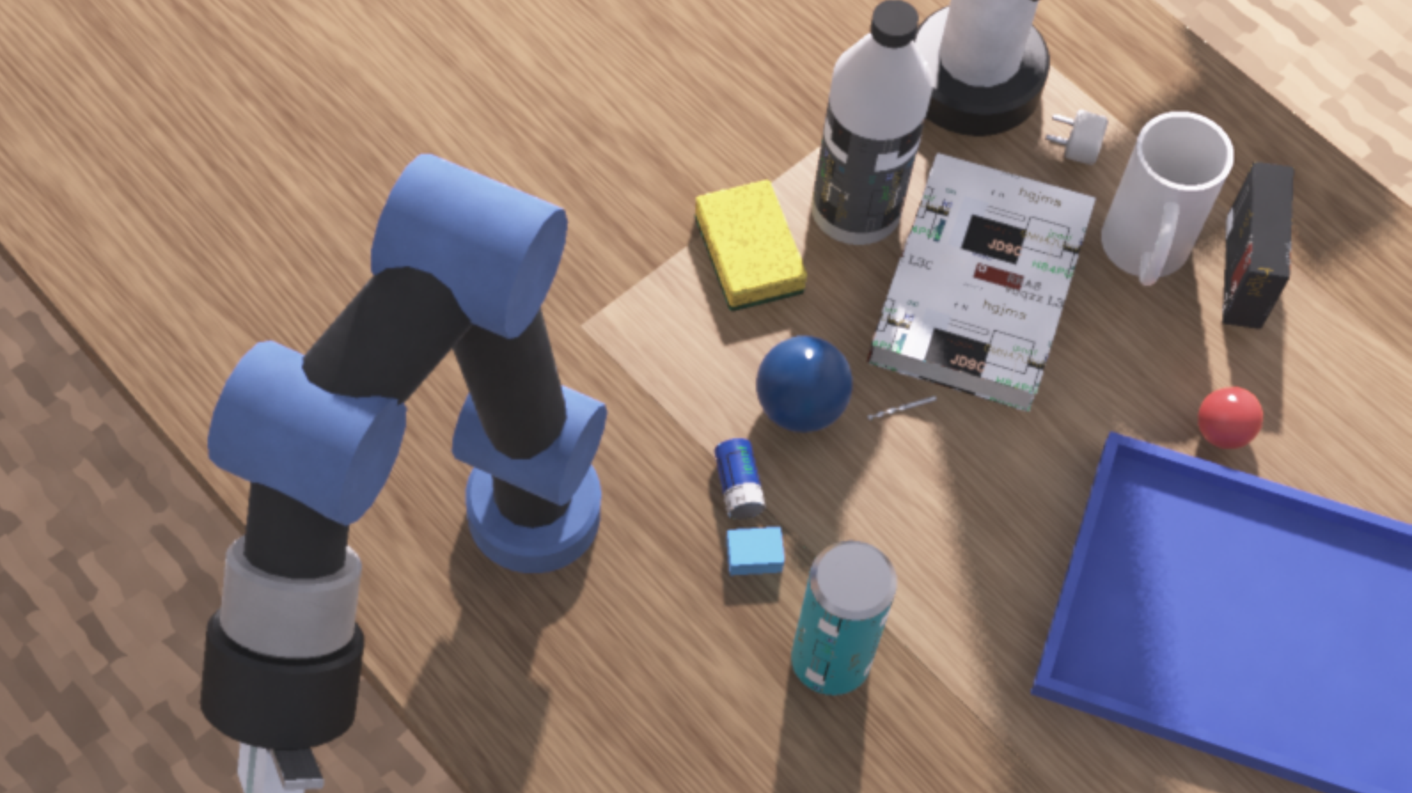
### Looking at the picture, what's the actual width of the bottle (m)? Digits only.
0.07

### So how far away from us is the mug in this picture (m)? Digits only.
1.42

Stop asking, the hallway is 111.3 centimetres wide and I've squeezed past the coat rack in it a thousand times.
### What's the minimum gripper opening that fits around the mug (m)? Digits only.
0.06

